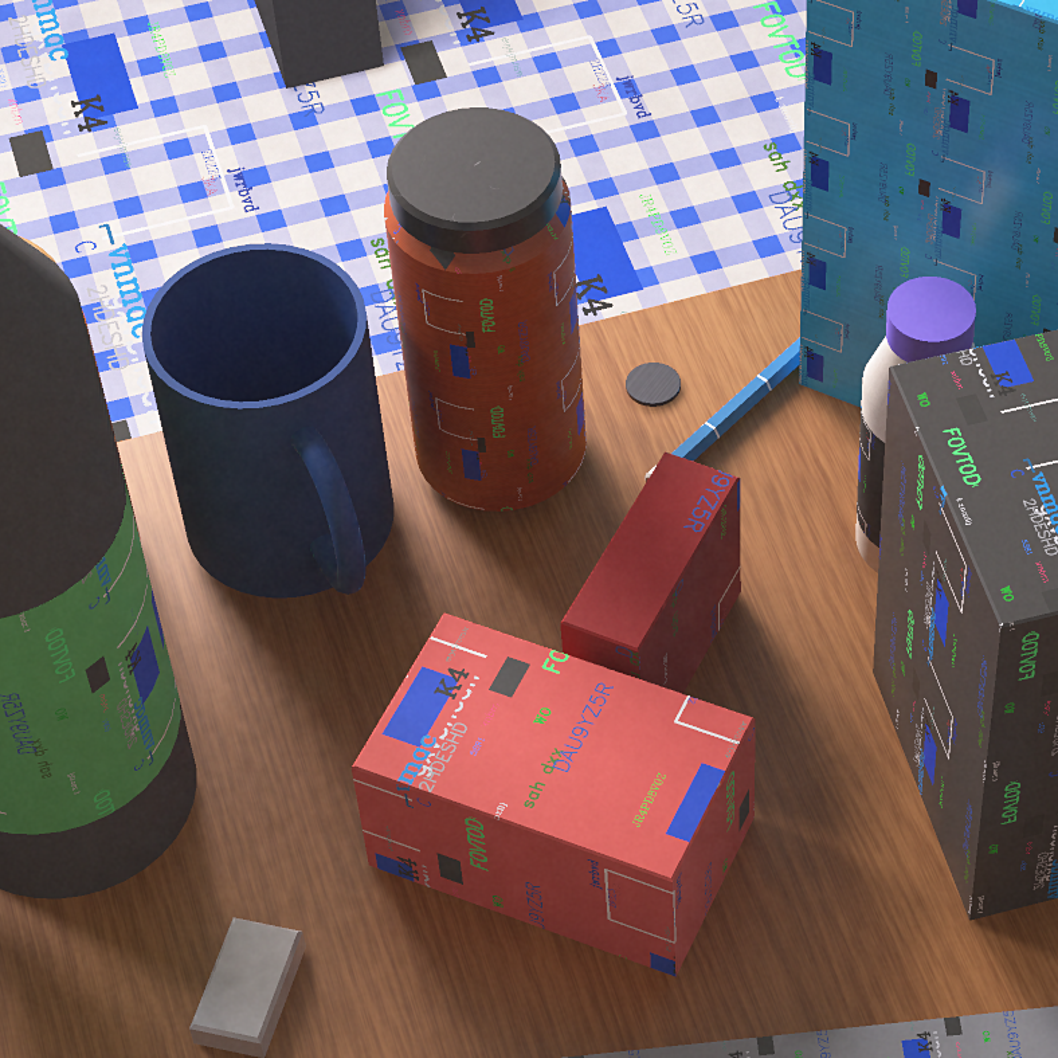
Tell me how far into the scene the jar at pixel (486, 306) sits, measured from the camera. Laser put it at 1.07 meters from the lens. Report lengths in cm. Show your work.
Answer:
Depth ≈ 107.0 cm (given)
There's nothing to calculate: the depth is 107.0 cm.
